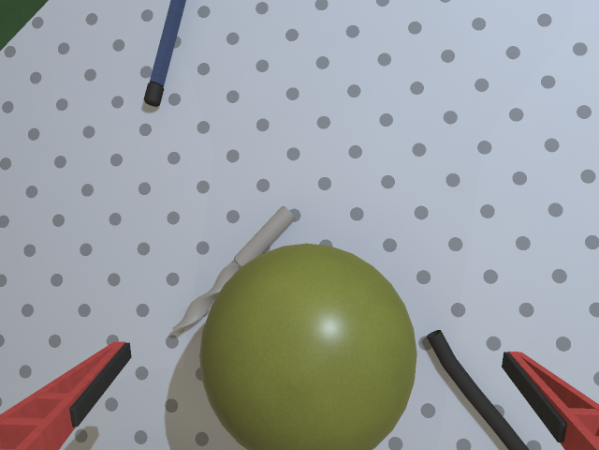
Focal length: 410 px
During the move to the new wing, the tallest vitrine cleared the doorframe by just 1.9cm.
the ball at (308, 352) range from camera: 11cm
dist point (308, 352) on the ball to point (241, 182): 10cm
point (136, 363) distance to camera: 18cm
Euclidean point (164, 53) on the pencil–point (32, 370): 16cm
